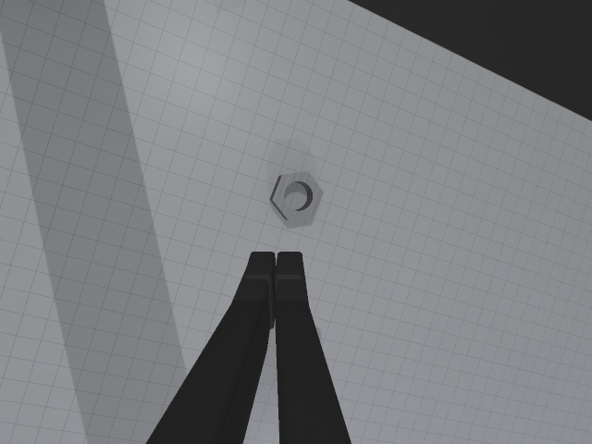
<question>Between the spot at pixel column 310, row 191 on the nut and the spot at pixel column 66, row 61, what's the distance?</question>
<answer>177 millimeters</answer>
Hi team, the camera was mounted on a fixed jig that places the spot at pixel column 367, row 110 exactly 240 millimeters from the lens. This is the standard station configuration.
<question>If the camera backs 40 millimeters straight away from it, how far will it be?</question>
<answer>280 millimeters</answer>
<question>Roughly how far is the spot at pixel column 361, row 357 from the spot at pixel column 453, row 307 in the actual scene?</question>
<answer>90 millimeters</answer>
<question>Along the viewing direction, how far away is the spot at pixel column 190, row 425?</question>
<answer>60 millimeters</answer>
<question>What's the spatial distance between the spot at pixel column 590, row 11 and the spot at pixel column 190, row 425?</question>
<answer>1681 millimeters</answer>
